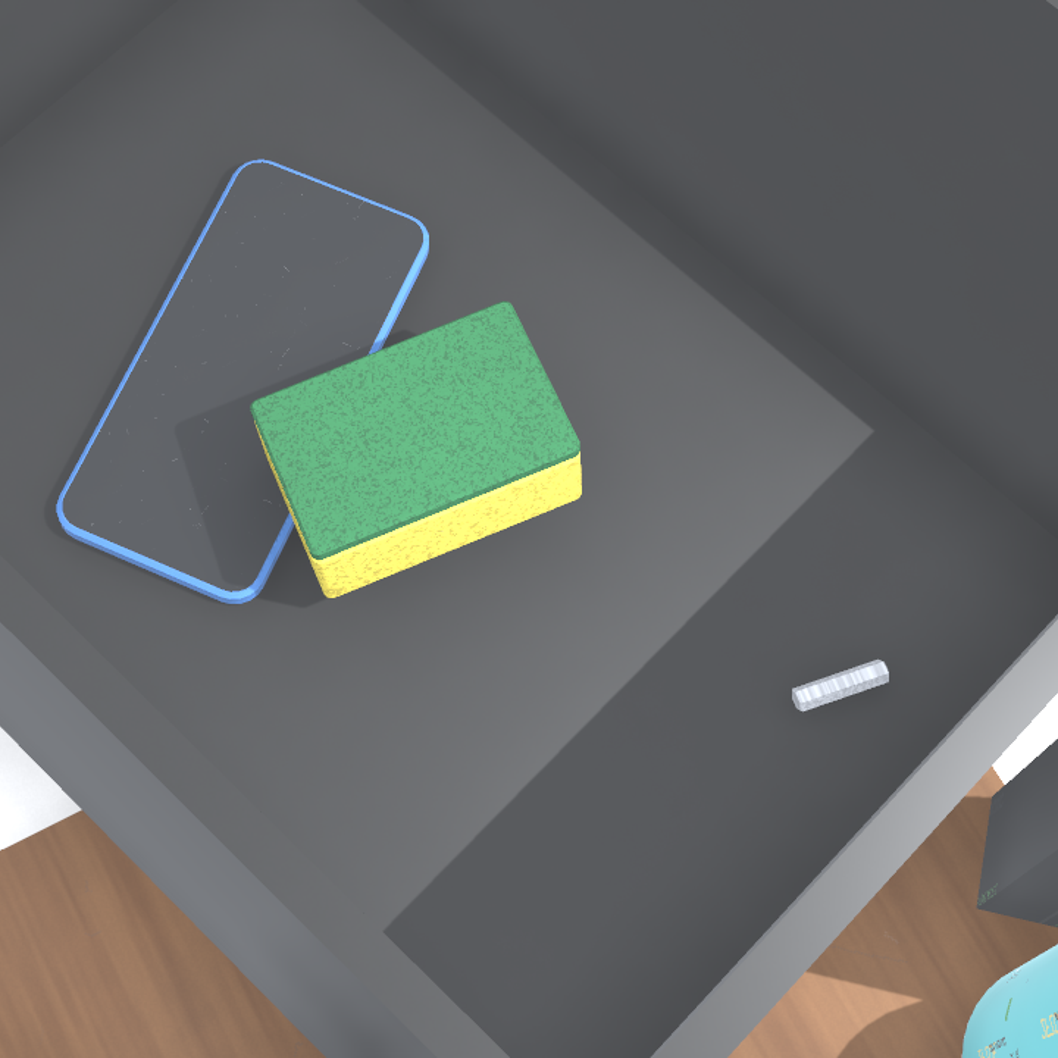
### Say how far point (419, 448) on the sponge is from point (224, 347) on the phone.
approx. 0.097 meters

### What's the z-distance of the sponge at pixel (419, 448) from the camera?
approx. 0.66 meters

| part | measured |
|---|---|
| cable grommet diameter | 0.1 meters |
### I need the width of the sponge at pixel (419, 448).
approx. 0.09 meters

